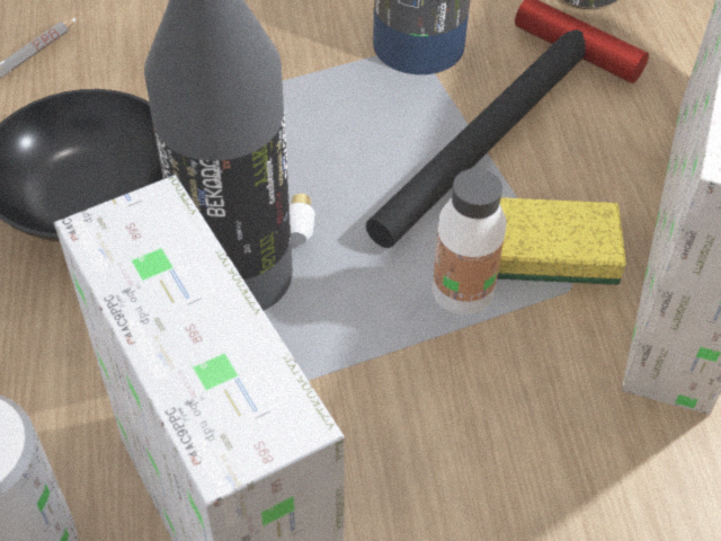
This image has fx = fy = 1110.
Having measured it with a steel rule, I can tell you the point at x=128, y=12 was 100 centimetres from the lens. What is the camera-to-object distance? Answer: 100 centimetres
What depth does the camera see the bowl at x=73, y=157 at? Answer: 88.2 centimetres
